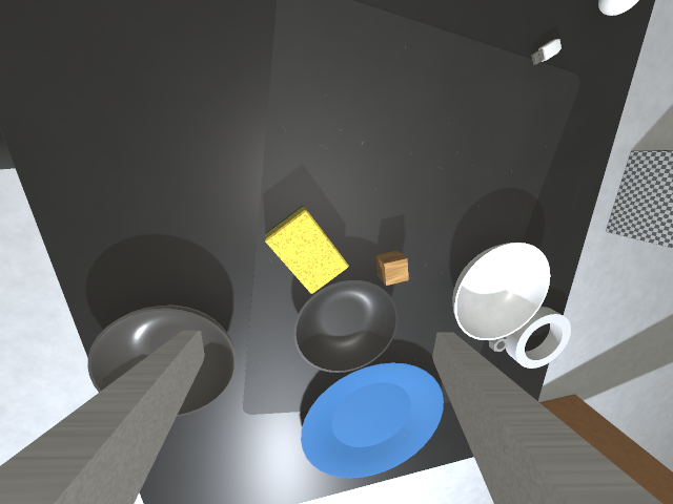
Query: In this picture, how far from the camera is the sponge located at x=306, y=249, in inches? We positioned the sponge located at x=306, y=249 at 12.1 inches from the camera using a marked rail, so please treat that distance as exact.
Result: 12.1
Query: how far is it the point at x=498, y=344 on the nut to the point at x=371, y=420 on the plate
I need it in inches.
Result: 9.2
